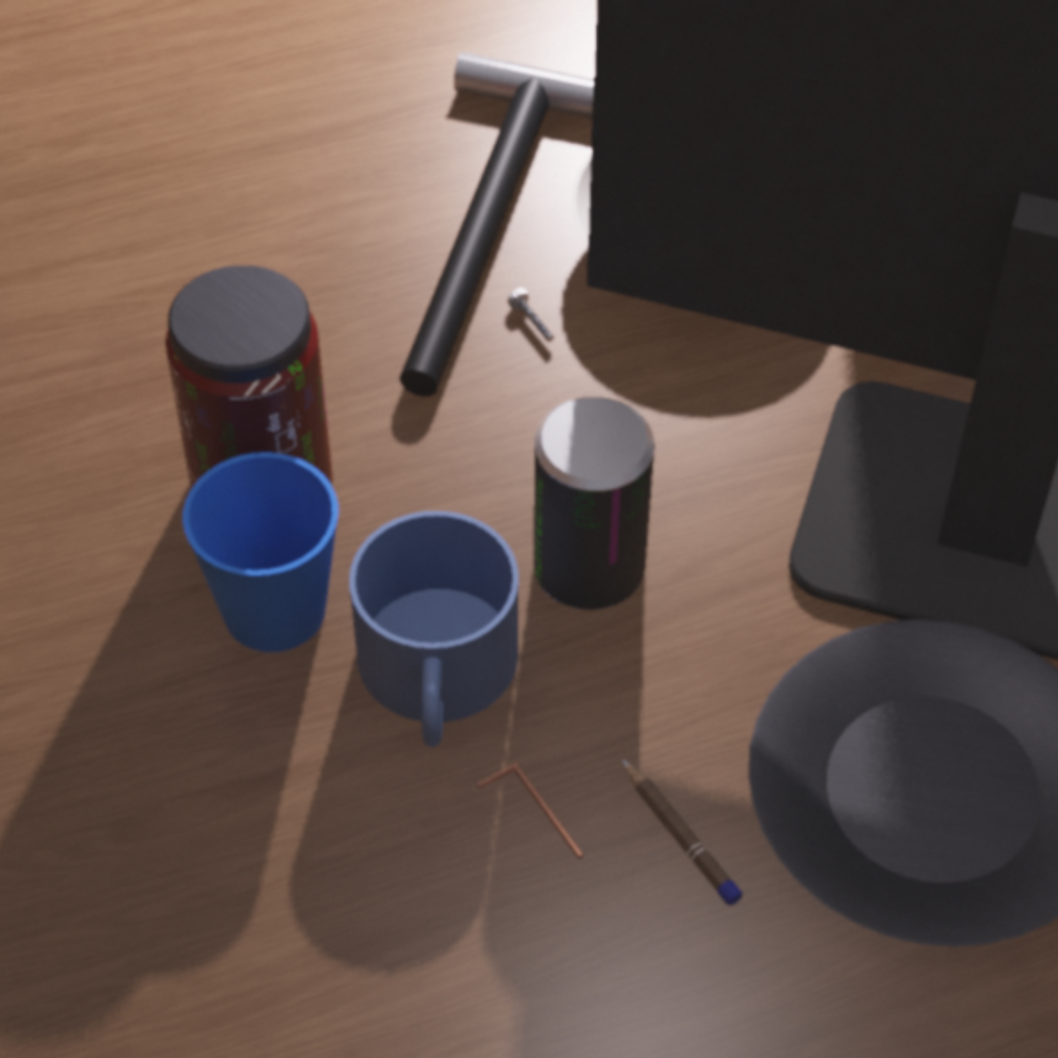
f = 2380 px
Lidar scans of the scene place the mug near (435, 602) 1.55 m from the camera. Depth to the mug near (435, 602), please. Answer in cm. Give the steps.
Distance = 155.0 cm, as given
So the depth is 155.0 cm.
